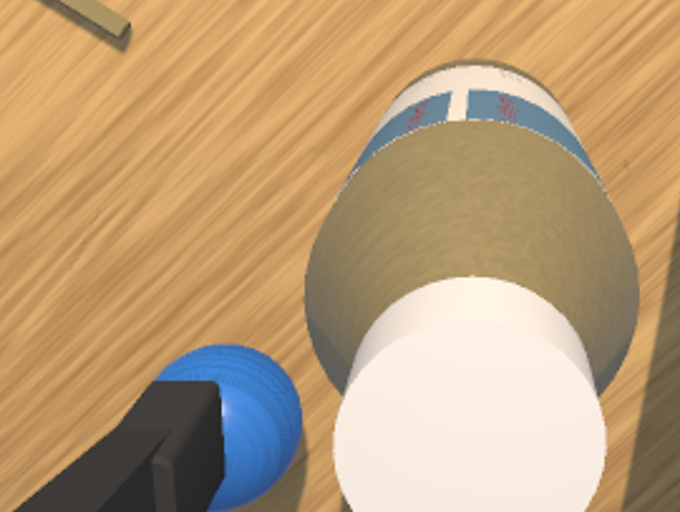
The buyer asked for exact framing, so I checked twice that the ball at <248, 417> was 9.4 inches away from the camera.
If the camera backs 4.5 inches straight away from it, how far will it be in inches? 13.9 inches.
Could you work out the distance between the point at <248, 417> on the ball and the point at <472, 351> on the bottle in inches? Approximately 5.6 inches.
